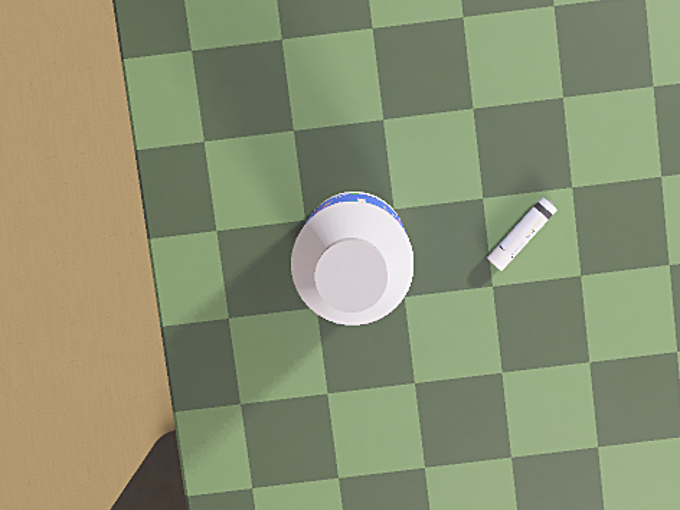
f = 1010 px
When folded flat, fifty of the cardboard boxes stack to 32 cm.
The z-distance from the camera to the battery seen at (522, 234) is 53.1 cm.
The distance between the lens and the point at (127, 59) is 53.5 cm.
